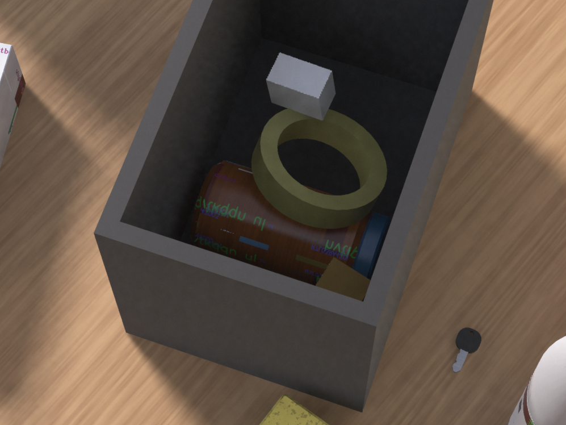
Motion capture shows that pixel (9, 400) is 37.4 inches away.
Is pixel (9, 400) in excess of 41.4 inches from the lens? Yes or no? no
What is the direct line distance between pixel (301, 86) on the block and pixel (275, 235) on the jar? 3.6 inches
